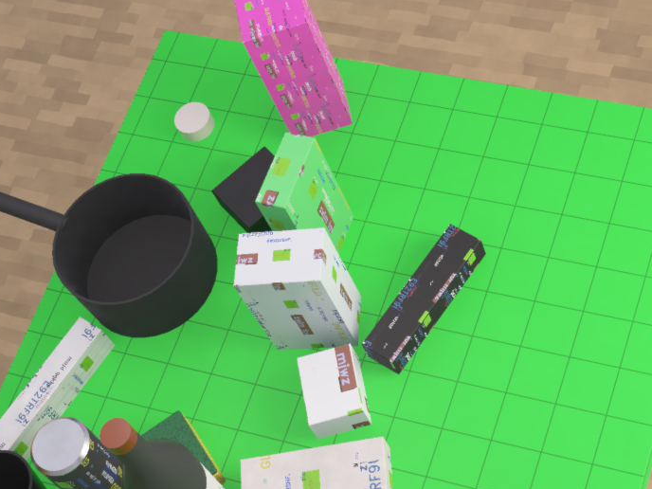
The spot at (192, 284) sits 183 cm from the camera.
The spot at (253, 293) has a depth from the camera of 169 cm.
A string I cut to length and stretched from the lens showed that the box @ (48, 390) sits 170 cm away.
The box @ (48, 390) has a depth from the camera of 170 cm.
